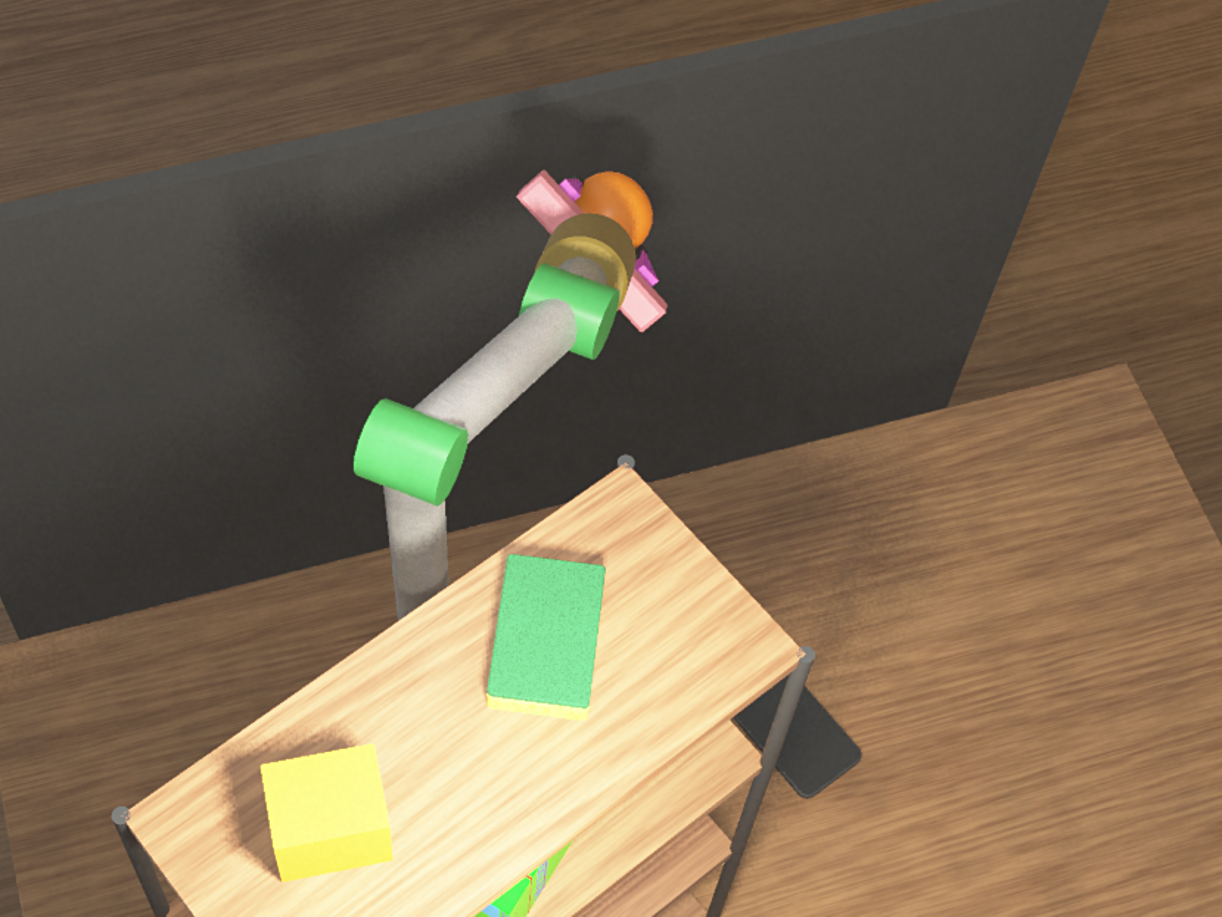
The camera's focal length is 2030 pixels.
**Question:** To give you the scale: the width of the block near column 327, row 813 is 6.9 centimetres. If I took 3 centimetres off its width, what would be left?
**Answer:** 3.9 centimetres

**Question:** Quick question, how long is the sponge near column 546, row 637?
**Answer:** 10.6 centimetres

